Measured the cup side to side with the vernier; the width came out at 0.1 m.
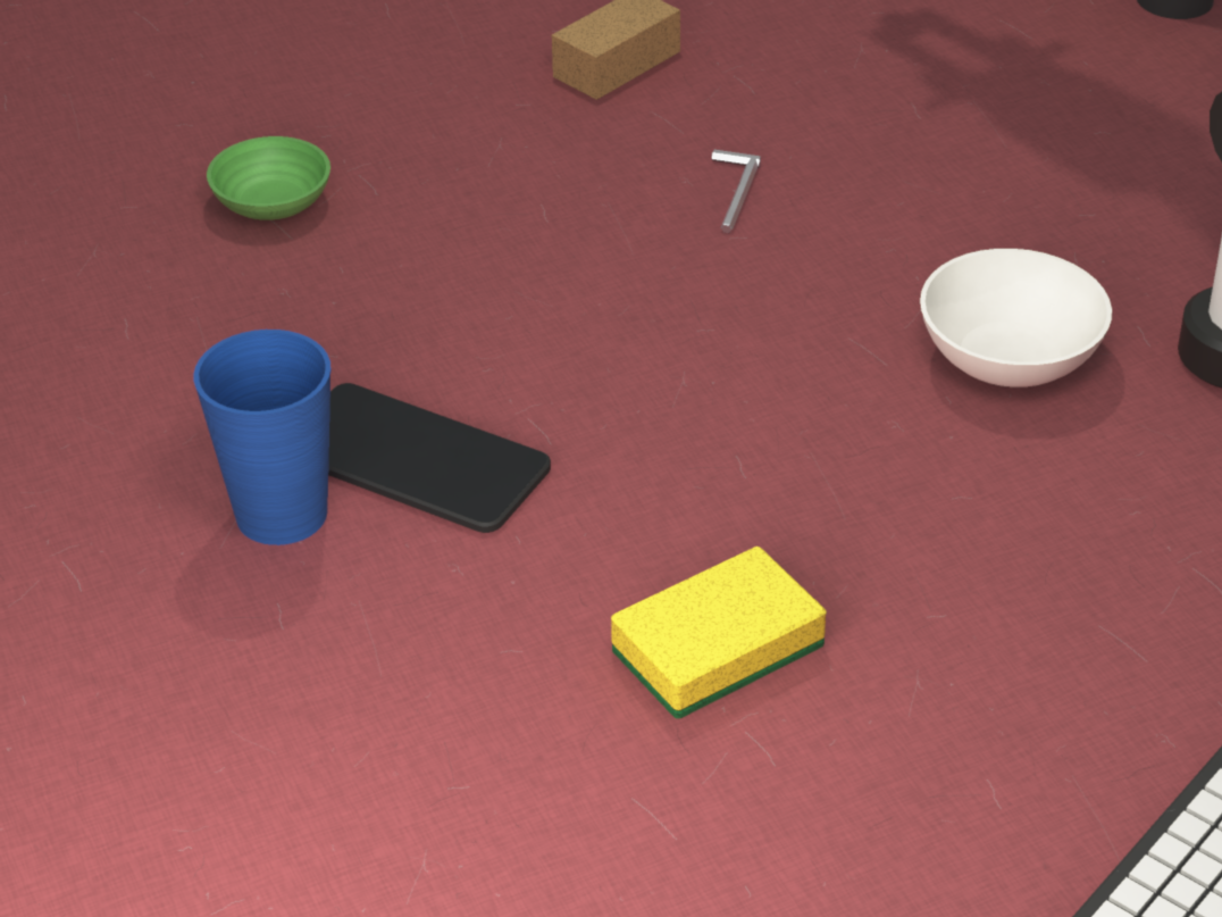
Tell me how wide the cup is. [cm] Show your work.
Physical size = 10.0 cm (from the question)
Answer: 10.0 cm
